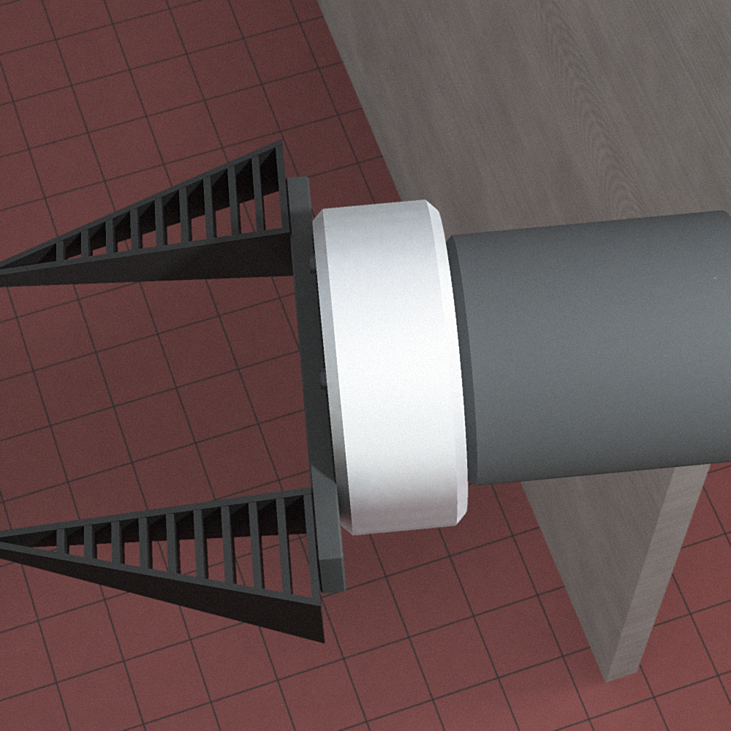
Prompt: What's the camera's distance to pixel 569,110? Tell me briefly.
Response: Somewhere near 0.992 meters.

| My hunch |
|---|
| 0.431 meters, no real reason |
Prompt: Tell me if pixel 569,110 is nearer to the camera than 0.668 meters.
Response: No.

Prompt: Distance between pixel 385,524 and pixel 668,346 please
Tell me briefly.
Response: approx 0.079 meters

